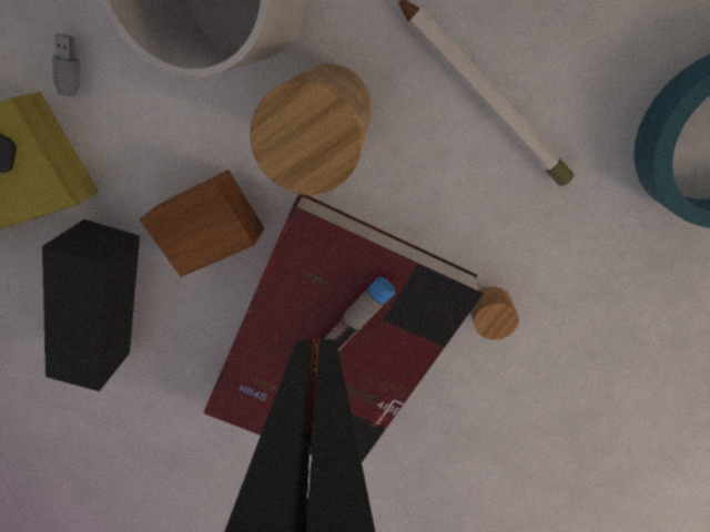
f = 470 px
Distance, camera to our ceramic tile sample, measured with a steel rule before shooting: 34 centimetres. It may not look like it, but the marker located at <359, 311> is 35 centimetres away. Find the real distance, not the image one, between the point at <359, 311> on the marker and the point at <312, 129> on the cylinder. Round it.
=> 16 centimetres.
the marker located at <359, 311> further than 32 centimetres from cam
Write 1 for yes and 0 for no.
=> 1
